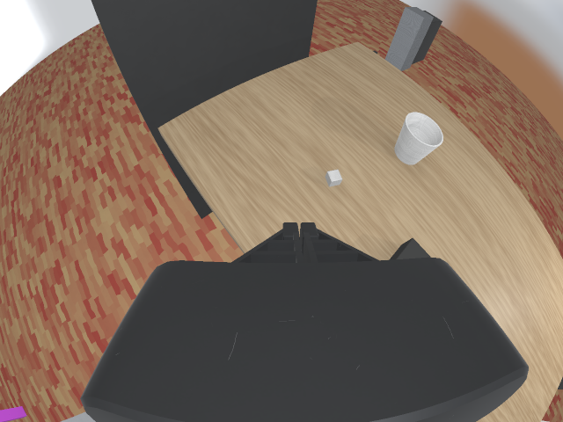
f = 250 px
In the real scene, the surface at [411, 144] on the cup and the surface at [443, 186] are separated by 126 mm, point to point.
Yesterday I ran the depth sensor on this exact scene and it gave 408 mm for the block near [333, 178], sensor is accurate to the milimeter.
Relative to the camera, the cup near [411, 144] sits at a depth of 402 mm.
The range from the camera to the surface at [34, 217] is 1265 mm.
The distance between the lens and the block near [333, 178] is 408 mm.
